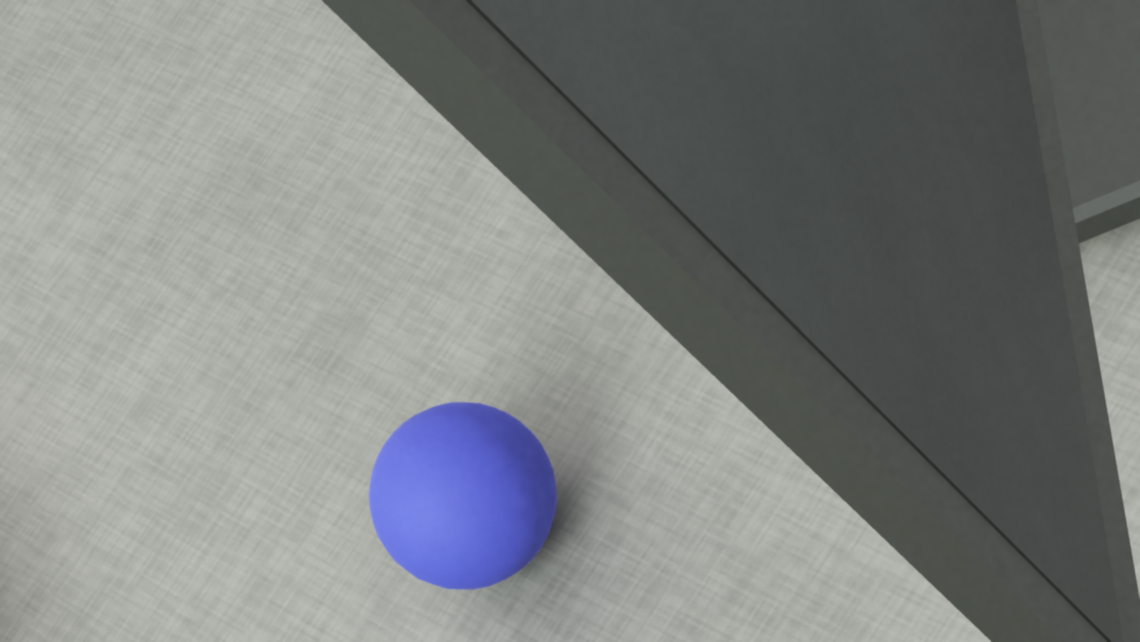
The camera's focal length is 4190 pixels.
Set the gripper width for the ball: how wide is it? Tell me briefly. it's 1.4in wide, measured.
1.4in
